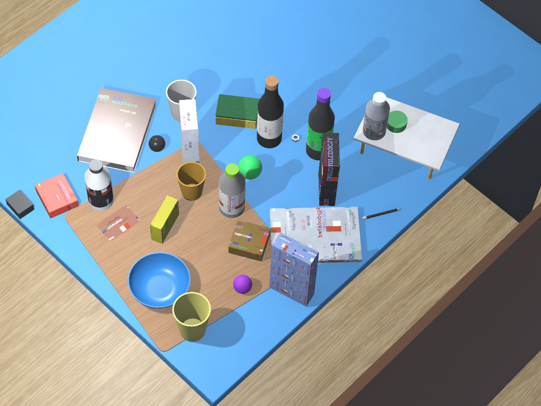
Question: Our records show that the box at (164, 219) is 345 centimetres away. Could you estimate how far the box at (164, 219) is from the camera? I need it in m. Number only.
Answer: 3.45

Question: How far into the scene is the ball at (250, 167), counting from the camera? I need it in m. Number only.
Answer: 3.56

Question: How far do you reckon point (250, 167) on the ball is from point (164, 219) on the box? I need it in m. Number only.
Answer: 0.27

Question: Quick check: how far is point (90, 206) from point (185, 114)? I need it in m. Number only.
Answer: 0.35

